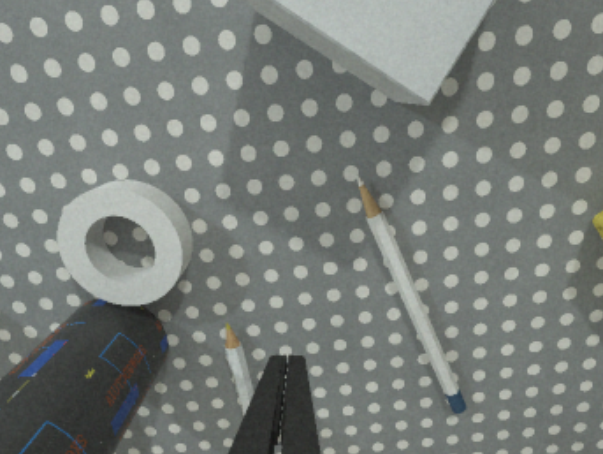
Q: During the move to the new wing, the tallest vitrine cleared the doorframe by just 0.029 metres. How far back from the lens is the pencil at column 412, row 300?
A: 0.219 metres
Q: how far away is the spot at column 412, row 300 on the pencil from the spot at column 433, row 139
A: 0.076 metres
